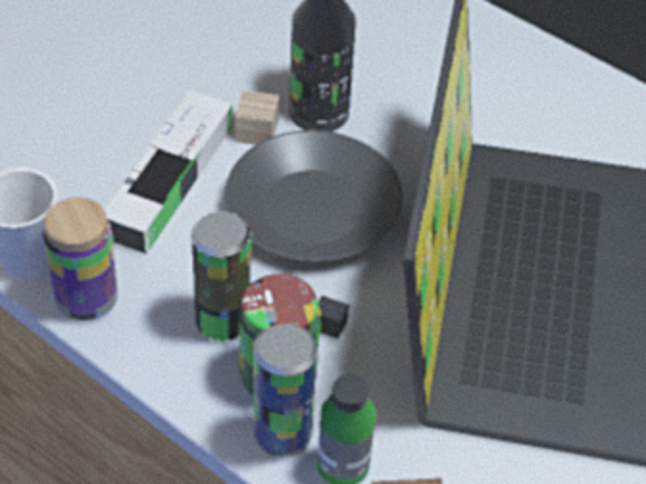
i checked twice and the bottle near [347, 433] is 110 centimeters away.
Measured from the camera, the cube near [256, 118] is 138 centimeters away.
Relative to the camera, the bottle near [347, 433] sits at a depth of 110 centimeters.
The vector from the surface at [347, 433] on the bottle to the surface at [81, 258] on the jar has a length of 27 centimeters.
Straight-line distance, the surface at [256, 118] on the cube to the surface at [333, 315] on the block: 25 centimeters.
